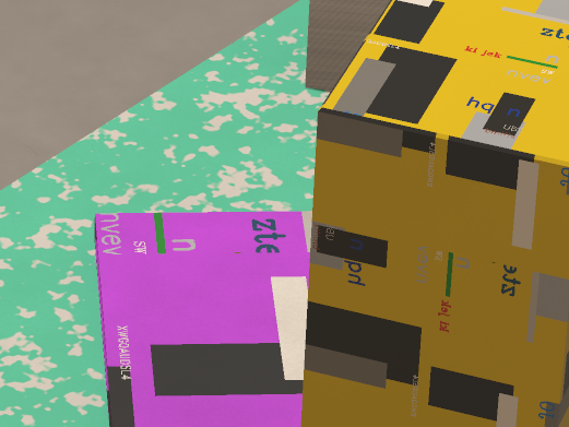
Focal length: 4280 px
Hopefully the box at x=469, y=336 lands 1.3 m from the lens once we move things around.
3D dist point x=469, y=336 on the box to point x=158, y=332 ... 0.21 m
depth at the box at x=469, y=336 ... 1.01 m
